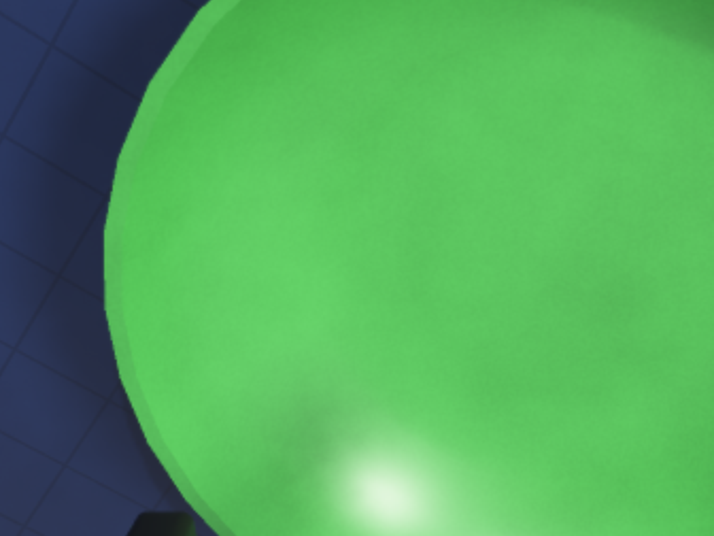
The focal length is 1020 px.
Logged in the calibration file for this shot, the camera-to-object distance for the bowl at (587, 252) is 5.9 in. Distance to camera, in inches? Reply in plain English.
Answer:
The camera depth at the bowl at (587, 252) is 5.9 in.
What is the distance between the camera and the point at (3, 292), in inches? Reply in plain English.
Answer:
Along the camera's viewing axis, the point at (3, 292) is 6.8 in out.
